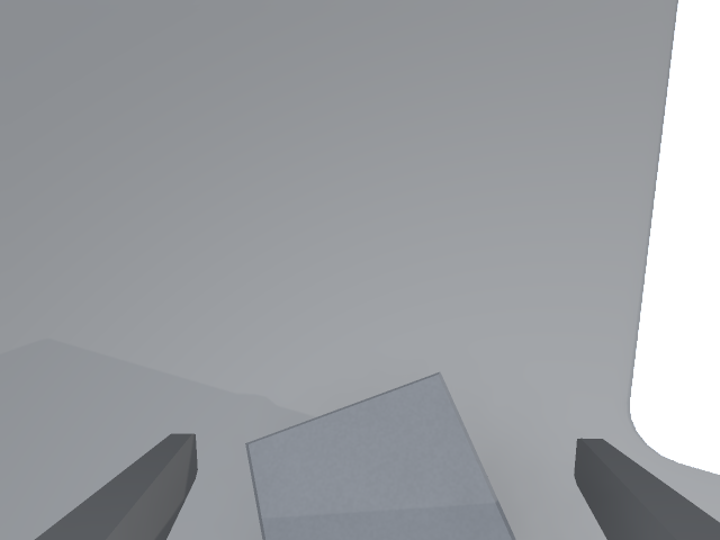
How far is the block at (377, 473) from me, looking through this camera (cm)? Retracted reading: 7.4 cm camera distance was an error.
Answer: Around 9.7 cm.
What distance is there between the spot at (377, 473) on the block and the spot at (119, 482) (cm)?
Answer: Around 4.4 cm.
